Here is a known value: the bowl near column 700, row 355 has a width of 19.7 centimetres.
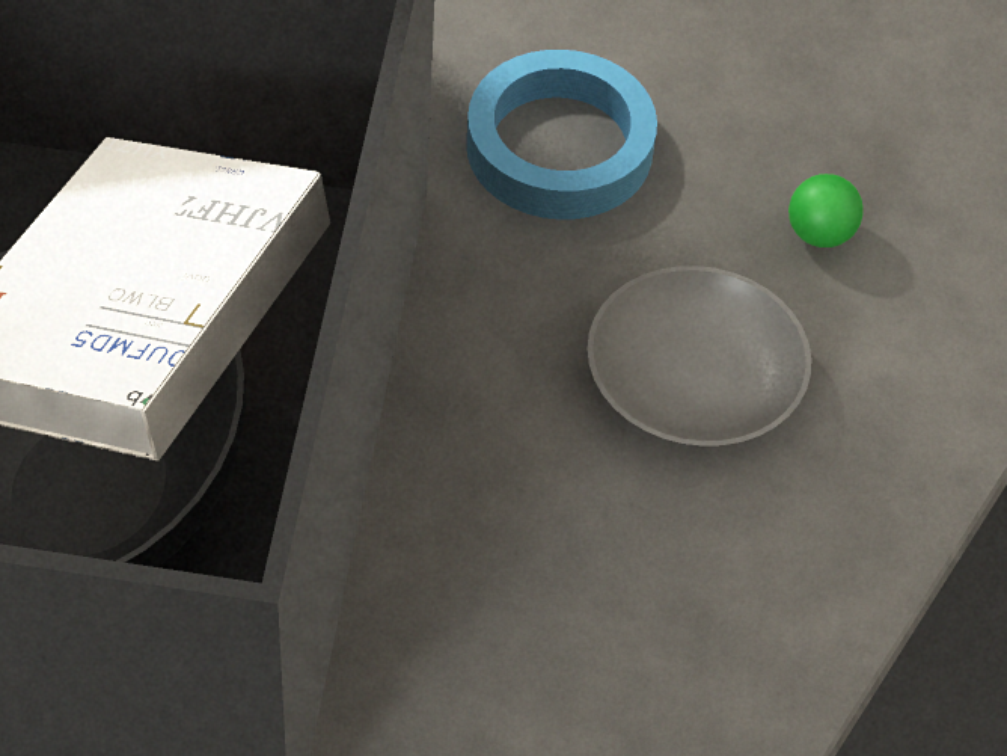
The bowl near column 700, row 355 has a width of 19.7 centimetres.
